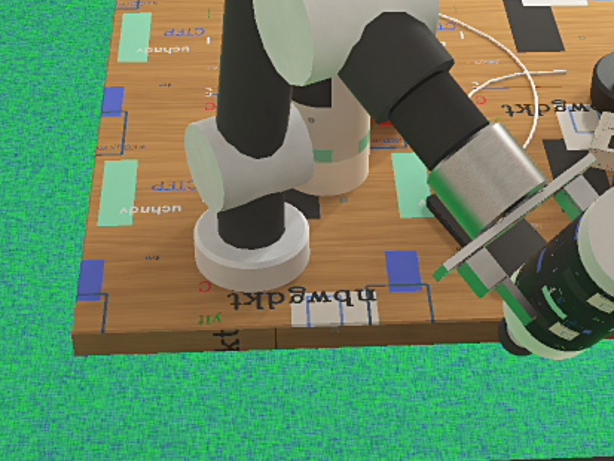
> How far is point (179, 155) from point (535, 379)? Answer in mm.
The straight-line distance between point (179, 155) and point (535, 379) is 1128 mm.
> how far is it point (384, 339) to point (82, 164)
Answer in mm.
Taking depth into account, point (384, 339) and point (82, 164) are 1702 mm apart.
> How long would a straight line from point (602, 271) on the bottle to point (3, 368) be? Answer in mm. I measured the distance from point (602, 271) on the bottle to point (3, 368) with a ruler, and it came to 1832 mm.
Measured in 3D, the distance from point (602, 271) on the bottle to point (3, 368) is 1832 mm.
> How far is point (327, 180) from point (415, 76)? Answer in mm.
The straight-line distance between point (327, 180) and point (415, 76) is 560 mm.
